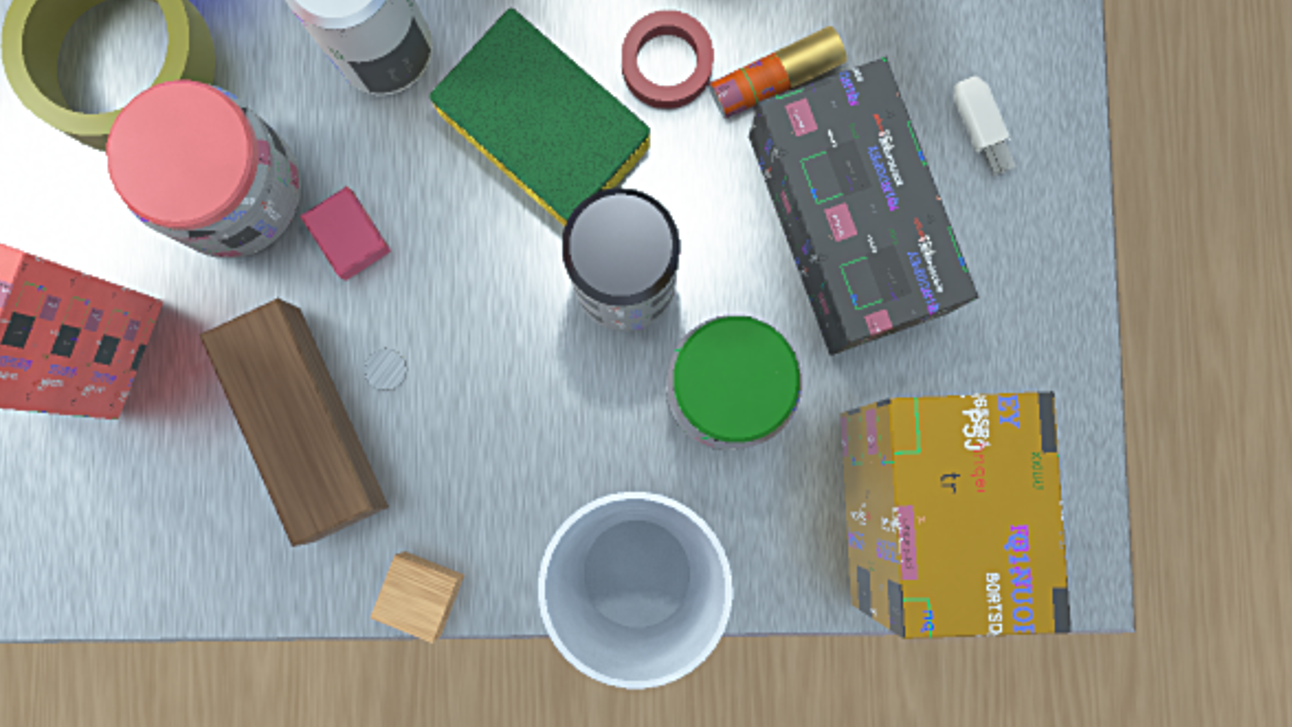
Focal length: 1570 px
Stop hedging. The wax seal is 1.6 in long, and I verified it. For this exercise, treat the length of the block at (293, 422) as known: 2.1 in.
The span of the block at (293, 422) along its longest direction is 2.1 in.
